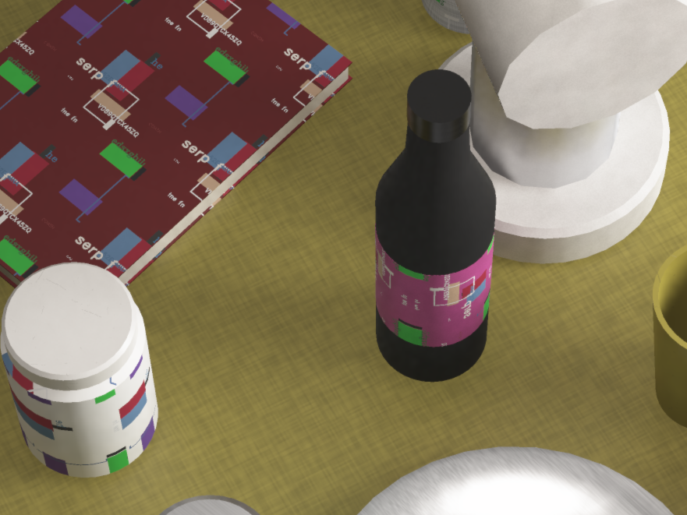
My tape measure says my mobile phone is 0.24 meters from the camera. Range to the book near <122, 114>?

approx. 1.47 meters

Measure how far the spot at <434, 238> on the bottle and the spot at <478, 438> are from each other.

approx. 0.15 meters

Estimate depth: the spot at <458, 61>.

approx. 1.46 meters

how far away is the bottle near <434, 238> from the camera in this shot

approx. 1.28 meters

